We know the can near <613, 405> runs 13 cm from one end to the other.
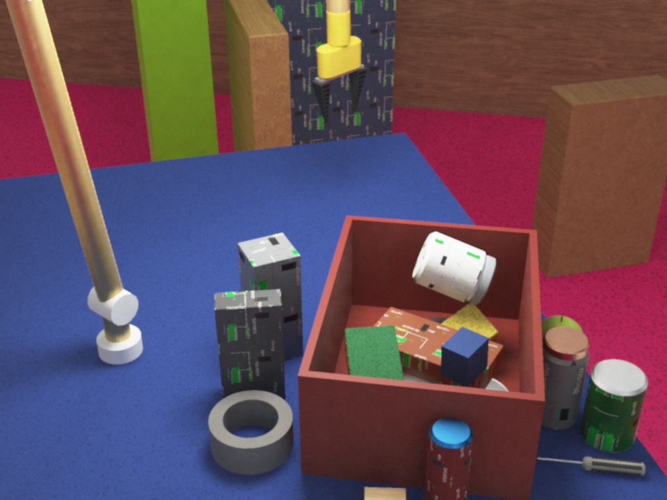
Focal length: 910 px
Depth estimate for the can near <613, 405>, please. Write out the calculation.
Real size ≈ 13.0 cm (your figure)
Opposite edges: (603, 451), (623, 360)
Size in pixels = √((623 - 603)² + (451 - 360)²) = 93 px
Distance from the camera = focal length · real size / size in pixels = 910 · 13.0 / 93 = 127.2 cm
